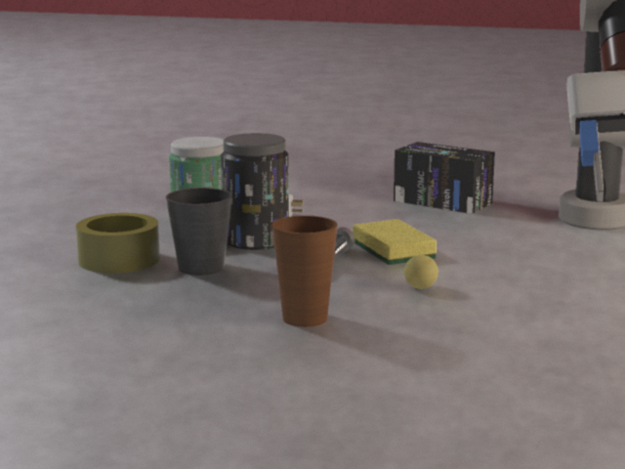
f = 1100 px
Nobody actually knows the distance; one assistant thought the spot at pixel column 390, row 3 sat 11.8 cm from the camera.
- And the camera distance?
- Estimated at 401.6 cm.
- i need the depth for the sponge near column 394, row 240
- Roughly 139.3 cm.
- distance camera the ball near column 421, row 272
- I'd say 127.2 cm.
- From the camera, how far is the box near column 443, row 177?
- 161.1 cm, roughly.
